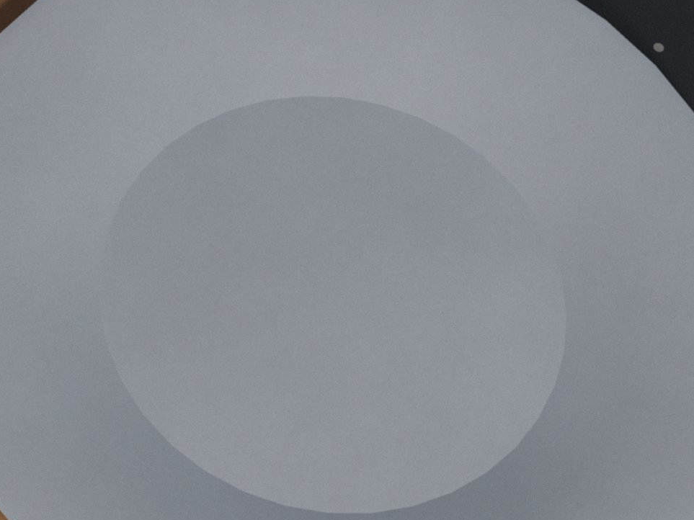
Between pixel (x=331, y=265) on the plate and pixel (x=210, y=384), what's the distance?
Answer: Looks like 36 mm.
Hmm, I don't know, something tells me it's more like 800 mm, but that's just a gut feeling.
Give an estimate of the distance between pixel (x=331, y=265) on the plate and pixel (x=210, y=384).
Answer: Estimated: 36 mm.
